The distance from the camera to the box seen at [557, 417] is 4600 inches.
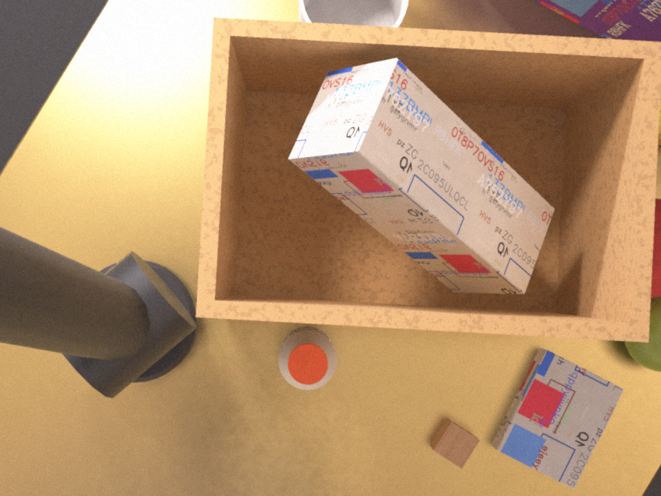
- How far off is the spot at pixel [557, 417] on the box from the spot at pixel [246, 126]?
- roughly 14.2 inches
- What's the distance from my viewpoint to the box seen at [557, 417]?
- It looks closer to 36.2 inches, so I'd double-check that 4600 inches.
